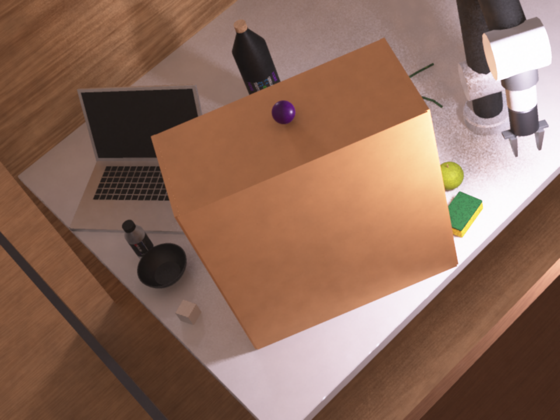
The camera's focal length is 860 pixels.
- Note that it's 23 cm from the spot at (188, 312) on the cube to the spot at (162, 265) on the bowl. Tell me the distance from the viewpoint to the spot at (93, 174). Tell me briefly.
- It's 282 cm away.
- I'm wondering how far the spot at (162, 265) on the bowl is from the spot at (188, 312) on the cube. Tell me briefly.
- I get 23 cm.
